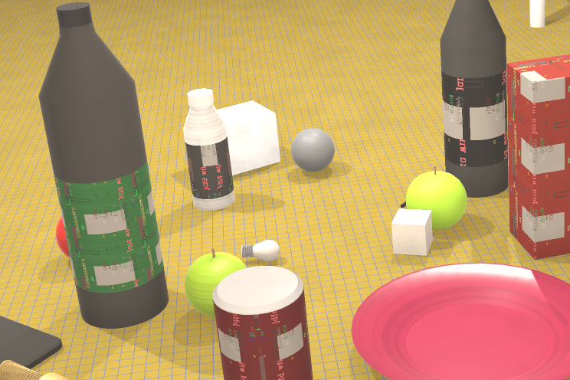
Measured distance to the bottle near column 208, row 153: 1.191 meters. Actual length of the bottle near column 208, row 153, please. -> 0.149 meters.
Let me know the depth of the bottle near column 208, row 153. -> The camera is 1.191 meters from the bottle near column 208, row 153.
